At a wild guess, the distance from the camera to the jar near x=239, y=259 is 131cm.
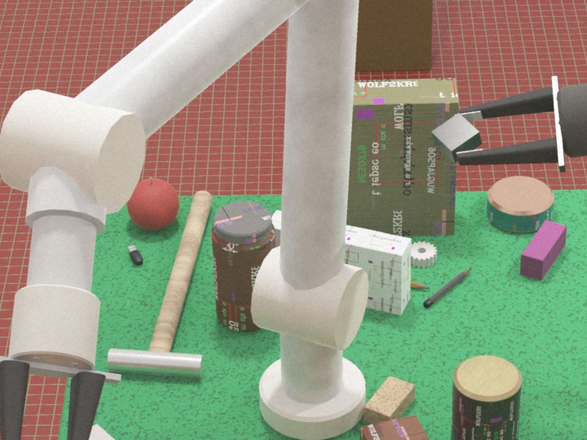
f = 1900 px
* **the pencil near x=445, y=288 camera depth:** 233cm
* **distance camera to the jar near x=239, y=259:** 221cm
